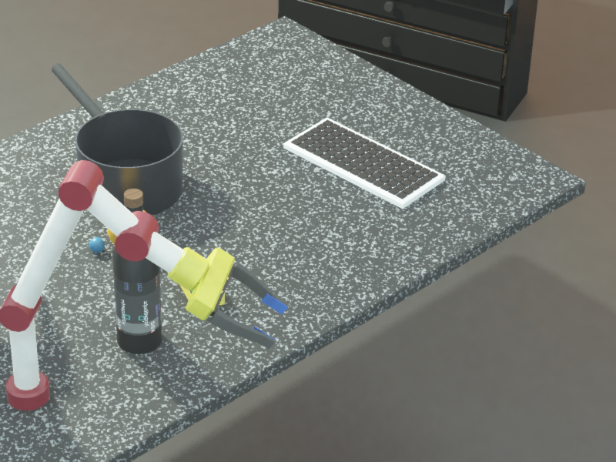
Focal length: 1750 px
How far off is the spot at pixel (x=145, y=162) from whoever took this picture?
around 339 centimeters
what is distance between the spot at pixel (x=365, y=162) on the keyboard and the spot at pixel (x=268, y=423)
around 66 centimeters
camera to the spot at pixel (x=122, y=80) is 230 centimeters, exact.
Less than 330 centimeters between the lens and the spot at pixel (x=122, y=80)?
yes
